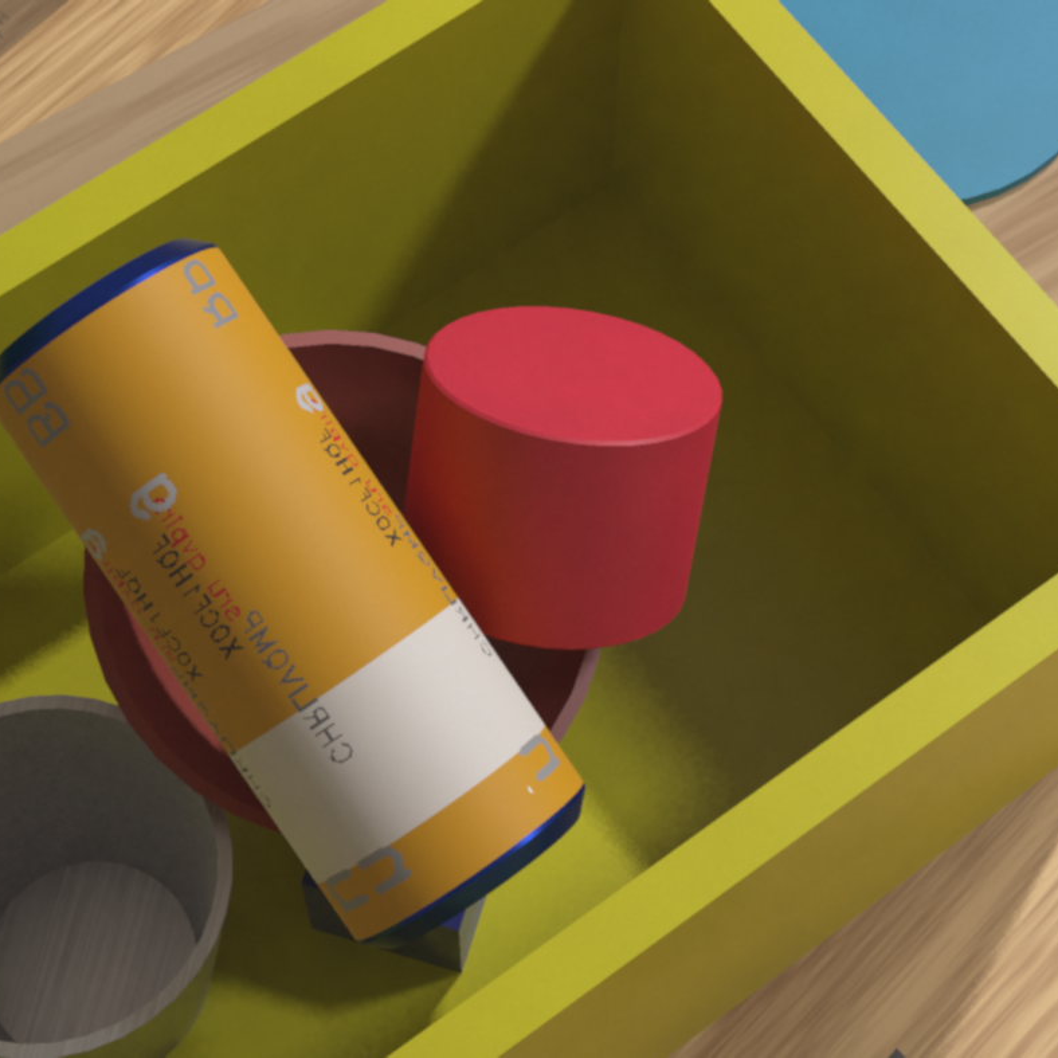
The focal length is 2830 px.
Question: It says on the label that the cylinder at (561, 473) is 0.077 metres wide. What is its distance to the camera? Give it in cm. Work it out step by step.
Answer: Physical size: about 7.7 cm, as given
Edge pixels: (411, 455), (703, 500)
Size in the image = sqrt((703 - 411)^2 + (500 - 455)^2) = 295 px
Distance from the camera = focal length * physical size / size in the image = 2830 * 7.7 / 295 = 73.9 cm
